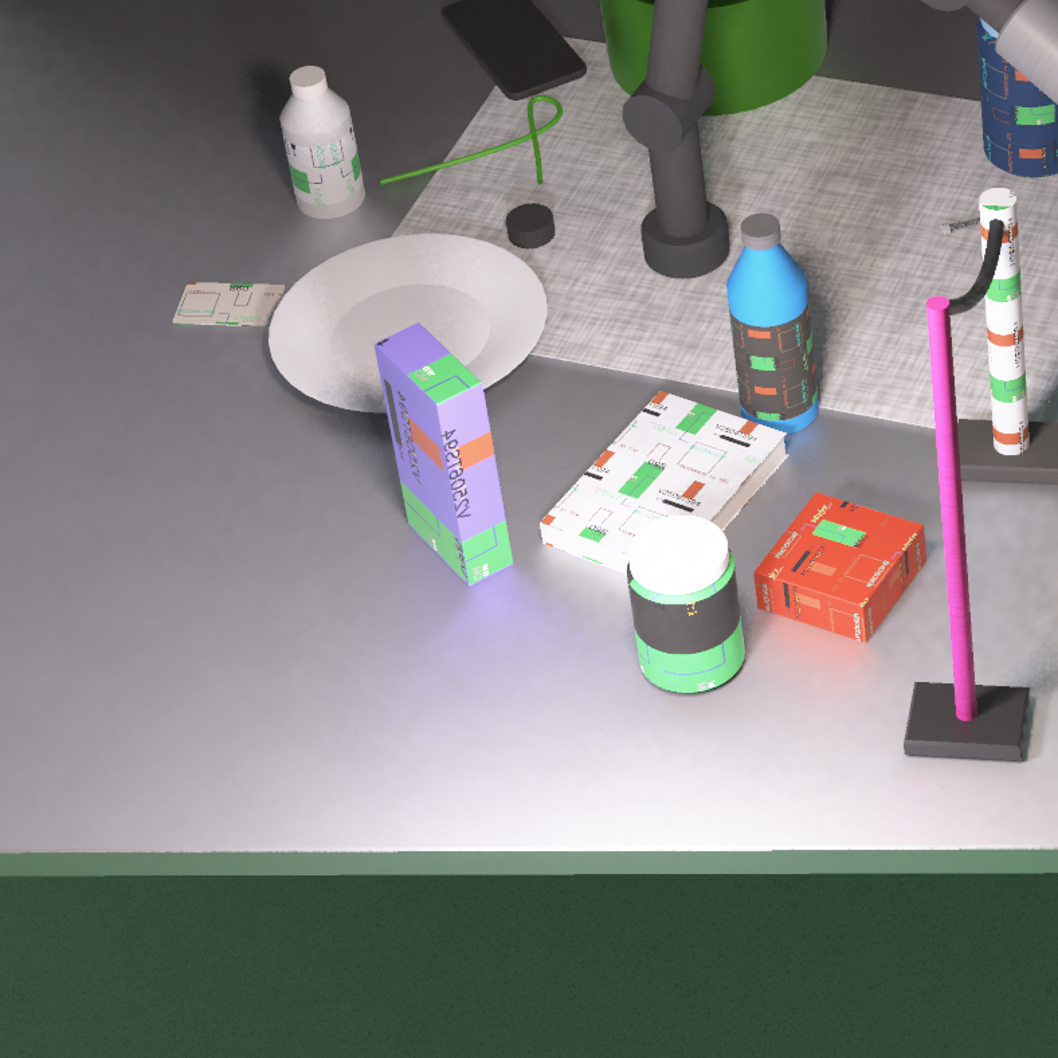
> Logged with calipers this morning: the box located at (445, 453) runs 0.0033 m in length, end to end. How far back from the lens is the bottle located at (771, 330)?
3.12 m.
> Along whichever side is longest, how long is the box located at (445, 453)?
Roughly 0.21 m. The 0.0033 m figure must have the wrong number or unit.
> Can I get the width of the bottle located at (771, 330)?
0.06 m.
